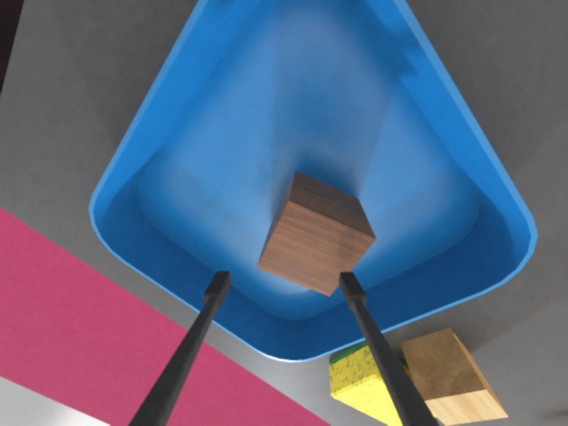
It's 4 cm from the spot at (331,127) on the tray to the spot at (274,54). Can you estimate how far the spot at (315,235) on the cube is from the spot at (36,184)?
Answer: 19 cm.
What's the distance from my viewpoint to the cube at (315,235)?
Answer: 9 cm.
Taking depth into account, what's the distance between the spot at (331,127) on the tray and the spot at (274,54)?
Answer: 4 cm.
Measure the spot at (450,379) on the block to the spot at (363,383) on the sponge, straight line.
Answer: 6 cm.
